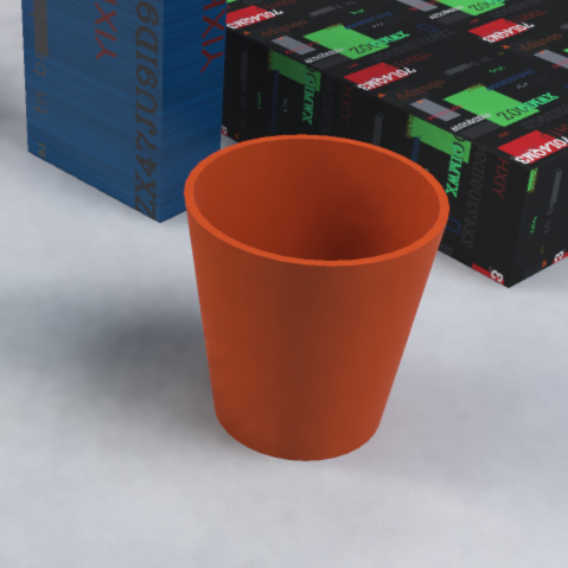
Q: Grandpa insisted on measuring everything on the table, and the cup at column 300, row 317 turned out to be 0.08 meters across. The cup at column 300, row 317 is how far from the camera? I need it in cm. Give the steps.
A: True span = 8.0 cm (your figure)
Edges: (193, 258), (410, 329)
Span in the image = √((410 − 193)² + (329 − 258)²) = 228 px
Focal length ≈ 1360 px
Distance = focal length × true span / span in the image = 1360 × 8.0 / 228 = 47.7 cm
